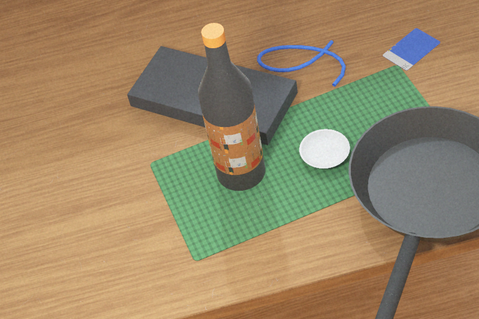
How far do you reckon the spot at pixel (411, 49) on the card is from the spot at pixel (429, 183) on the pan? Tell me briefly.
Roughly 0.28m.

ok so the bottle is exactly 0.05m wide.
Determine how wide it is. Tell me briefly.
Using the given value, 0.05m.

